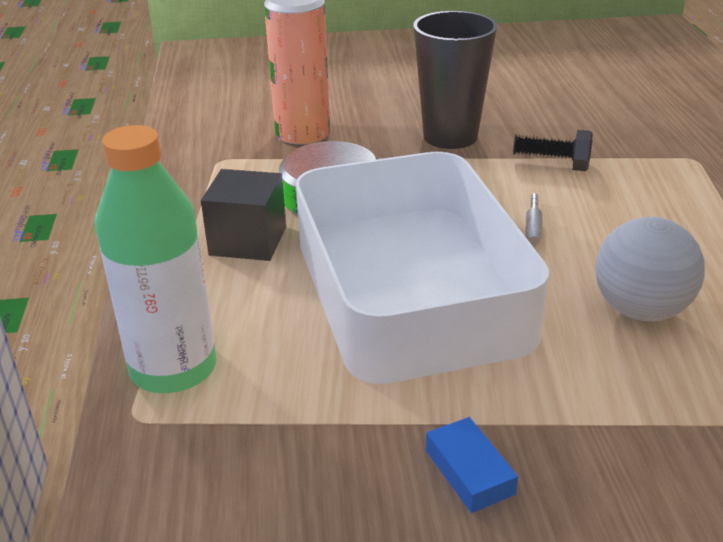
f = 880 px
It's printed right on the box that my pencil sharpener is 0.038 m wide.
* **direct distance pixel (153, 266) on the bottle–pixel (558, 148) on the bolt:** 0.415 m
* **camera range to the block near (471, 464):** 0.488 m
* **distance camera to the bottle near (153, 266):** 0.506 m
